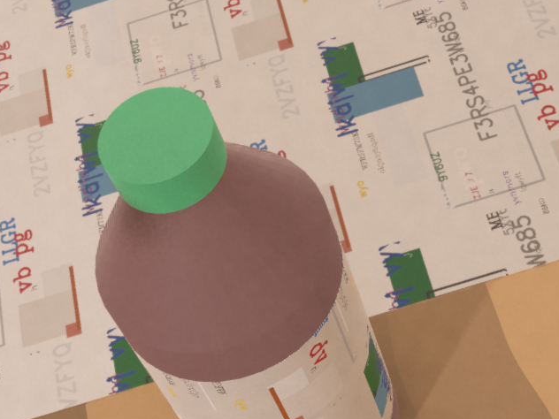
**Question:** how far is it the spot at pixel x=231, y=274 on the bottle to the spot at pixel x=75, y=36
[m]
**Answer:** About 1.427 m.

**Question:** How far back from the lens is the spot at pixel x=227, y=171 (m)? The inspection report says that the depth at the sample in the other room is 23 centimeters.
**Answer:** About 0.358 m.

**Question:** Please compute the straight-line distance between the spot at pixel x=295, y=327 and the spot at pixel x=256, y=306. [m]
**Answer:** About 0.016 m.

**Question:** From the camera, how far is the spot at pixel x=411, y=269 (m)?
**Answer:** About 1.443 m.

